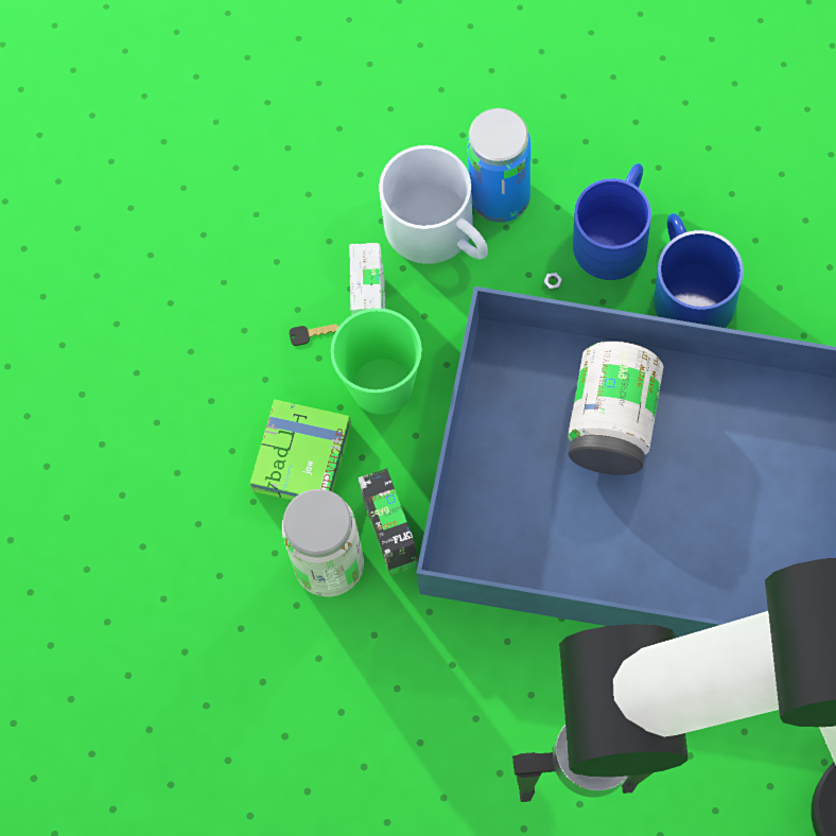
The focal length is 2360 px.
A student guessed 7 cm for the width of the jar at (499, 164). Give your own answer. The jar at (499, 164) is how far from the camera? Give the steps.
Physical span ≈ 6.1 cm
Edge pixels: (468, 165), (529, 165)
Span in the image = 529 - 468 = 61 px
Depth = focal length · physical span / span in the image = 2360 · 6.1 / 61 = 236.0 cm
